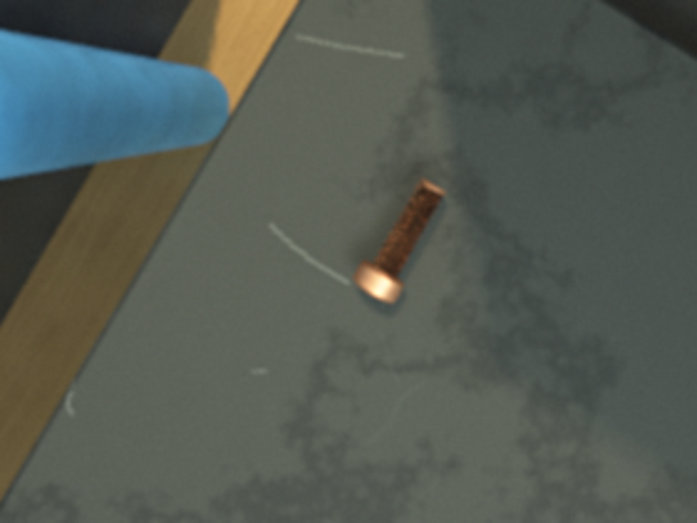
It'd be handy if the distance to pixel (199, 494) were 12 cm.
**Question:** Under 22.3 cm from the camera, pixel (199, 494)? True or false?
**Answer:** False.

